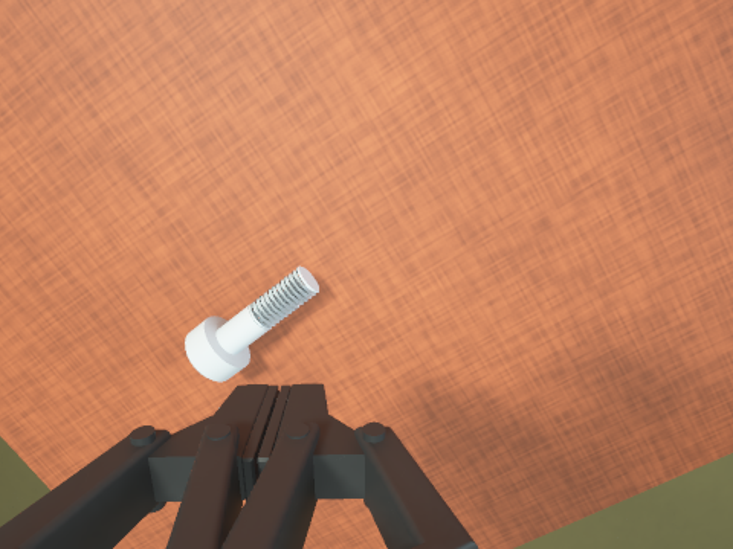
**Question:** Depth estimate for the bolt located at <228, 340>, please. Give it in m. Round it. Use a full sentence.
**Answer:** Relative to the camera, the bolt located at <228, 340> sits at a depth of 0.21 meters.

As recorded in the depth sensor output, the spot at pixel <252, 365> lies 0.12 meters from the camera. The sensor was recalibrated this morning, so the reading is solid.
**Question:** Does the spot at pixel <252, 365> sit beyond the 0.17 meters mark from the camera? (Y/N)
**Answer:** N

